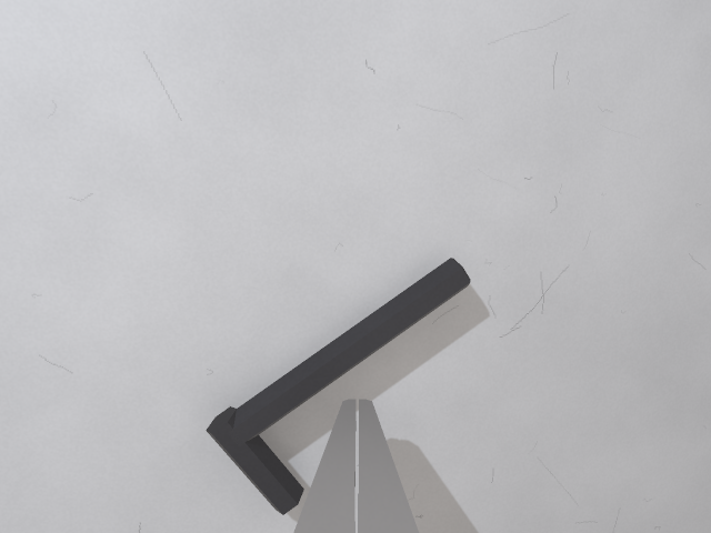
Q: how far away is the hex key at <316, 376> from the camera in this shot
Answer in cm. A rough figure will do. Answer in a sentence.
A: The z-distance from the camera to the hex key at <316, 376> is 11 centimeters.
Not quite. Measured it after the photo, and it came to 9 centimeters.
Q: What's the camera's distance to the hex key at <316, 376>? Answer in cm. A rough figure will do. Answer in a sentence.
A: The hex key at <316, 376> sits 9 centimeters from the camera.
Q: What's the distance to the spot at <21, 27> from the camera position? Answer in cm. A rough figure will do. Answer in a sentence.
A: Seen from the camera, the spot at <21, 27> lies at a depth of 8 centimeters.
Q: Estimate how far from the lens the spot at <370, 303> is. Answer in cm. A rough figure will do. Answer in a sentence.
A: The spot at <370, 303> sits 10 centimeters from the camera.
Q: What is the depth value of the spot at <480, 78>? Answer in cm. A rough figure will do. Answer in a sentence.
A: The spot at <480, 78> is at a depth of 9 centimeters.
